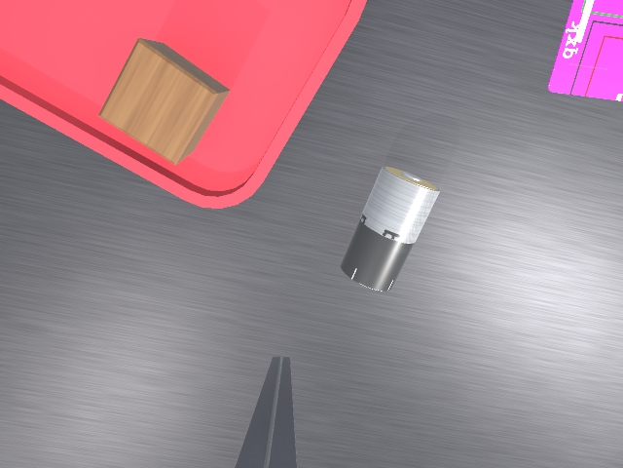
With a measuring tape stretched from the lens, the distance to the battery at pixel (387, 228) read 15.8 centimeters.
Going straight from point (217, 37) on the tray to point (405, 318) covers 14.1 centimeters.
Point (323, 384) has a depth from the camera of 21 centimeters.
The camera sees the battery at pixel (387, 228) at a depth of 15.8 centimeters.
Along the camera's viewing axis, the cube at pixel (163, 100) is 13.4 centimeters out.
